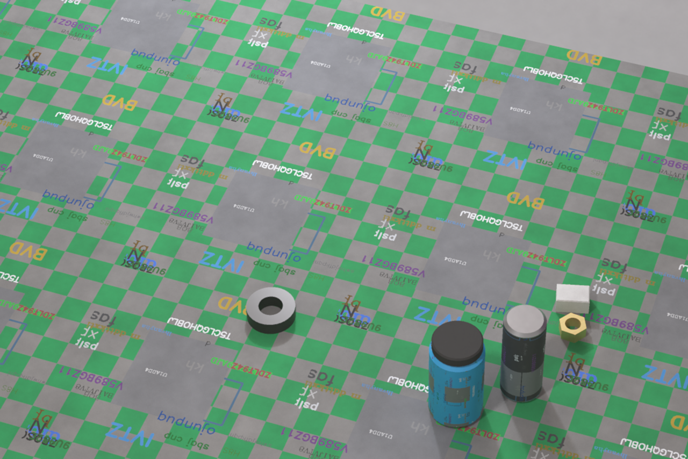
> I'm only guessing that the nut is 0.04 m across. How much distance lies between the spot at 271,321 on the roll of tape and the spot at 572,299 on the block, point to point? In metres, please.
Roughly 0.39 m
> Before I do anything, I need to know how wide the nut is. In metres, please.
Roughly 0.03 m
